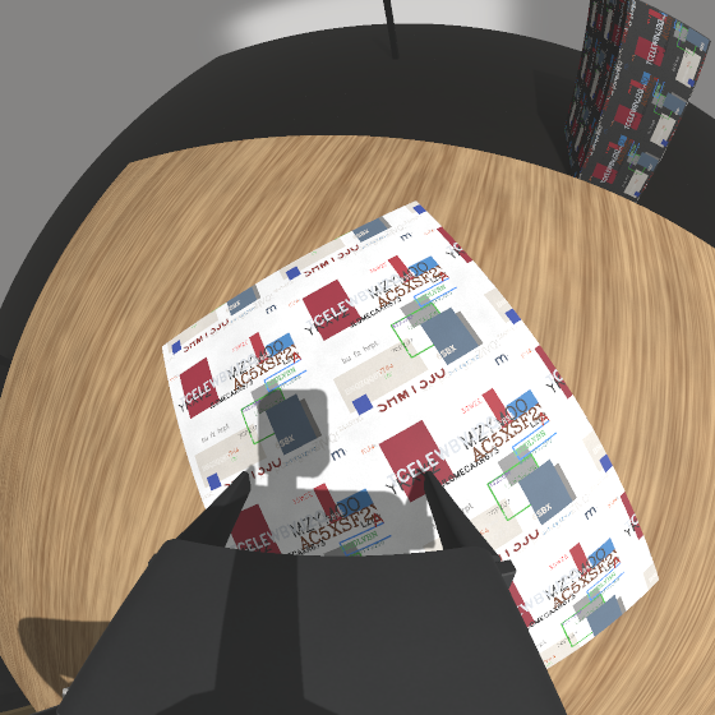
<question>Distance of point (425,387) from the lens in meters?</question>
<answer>approx. 0.156 m</answer>
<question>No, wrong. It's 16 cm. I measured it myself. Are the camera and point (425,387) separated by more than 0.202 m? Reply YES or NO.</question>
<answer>NO</answer>
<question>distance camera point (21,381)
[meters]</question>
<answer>approx. 0.249 m</answer>
